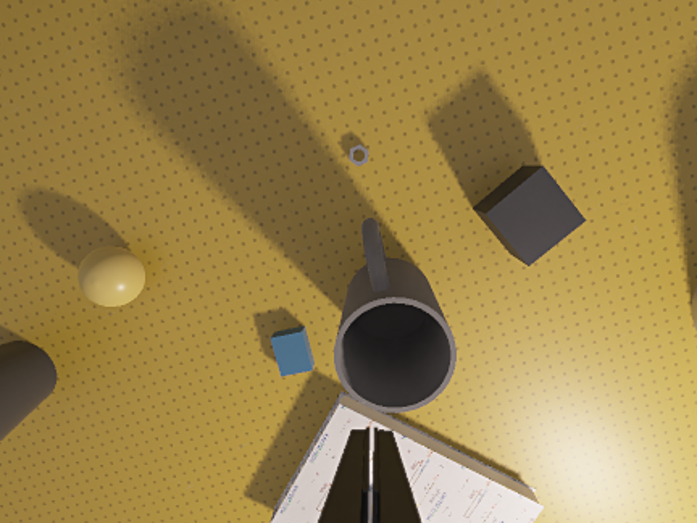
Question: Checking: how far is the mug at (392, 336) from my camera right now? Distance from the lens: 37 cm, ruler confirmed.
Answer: 37 cm

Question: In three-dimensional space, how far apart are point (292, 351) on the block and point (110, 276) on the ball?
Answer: 13.5 cm

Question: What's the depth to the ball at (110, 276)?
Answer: 33.5 cm

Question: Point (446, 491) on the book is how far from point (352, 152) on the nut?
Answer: 26.6 cm

